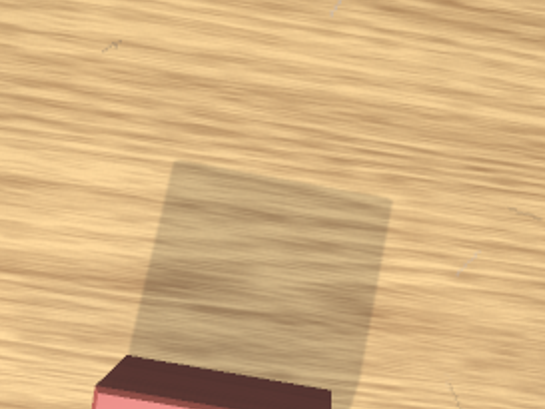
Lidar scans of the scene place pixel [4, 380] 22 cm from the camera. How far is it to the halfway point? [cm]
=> 11 cm
